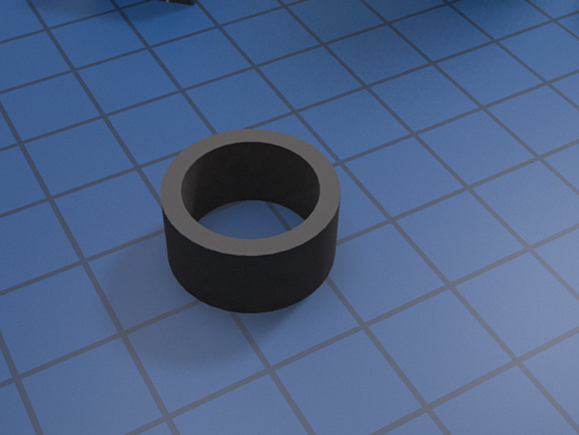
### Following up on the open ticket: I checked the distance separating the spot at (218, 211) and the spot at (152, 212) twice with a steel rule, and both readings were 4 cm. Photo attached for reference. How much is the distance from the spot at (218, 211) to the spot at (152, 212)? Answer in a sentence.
It comes to 4 cm.

